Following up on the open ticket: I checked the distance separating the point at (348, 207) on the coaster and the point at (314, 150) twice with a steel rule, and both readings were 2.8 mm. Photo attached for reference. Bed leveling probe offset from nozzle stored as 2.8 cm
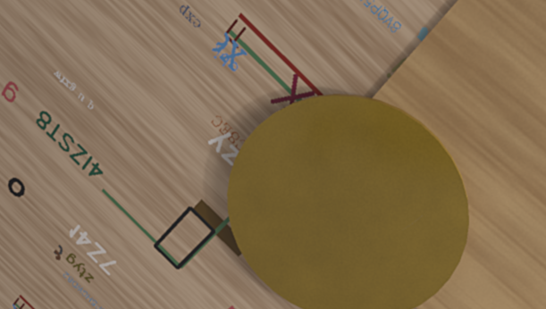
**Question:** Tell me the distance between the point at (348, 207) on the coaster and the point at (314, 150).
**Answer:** Roughly 2.8 cm. The 2.8 mm figure must have the wrong number or unit.

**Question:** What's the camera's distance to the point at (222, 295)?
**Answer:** about 24.9 cm

